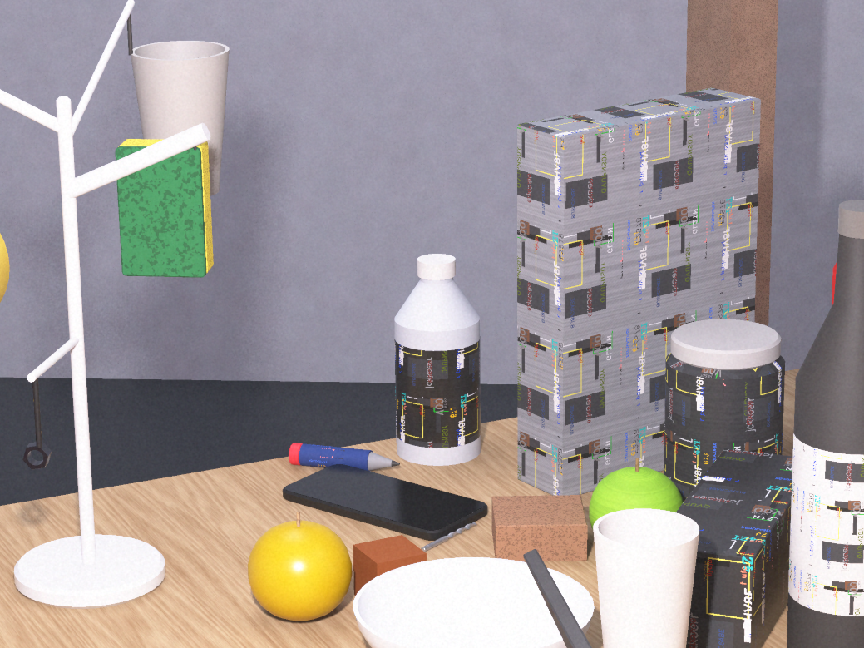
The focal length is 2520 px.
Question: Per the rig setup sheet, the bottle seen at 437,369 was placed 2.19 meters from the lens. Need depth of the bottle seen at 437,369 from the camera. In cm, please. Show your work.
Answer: Depth ≈ 219.0 cm (your figure)
No estimate is needed, so the answer is 219.0 cm.
